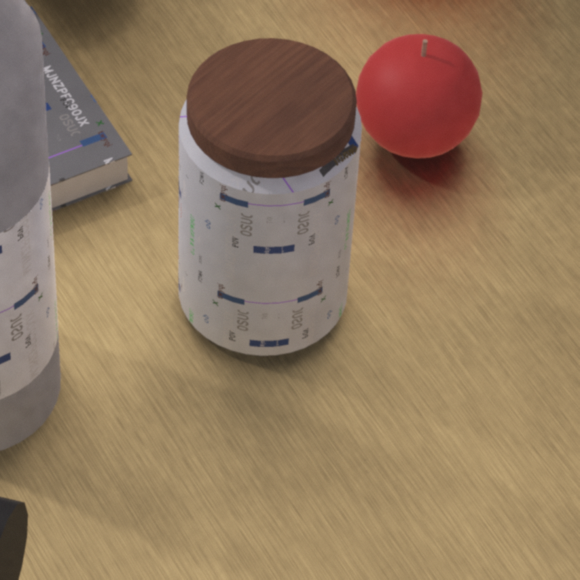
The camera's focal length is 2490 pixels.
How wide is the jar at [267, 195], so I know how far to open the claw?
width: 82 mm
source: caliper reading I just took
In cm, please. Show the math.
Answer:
Physical span: about 8.2 cm (given)
No estimate is needed, so the answer is 8.2 cm.
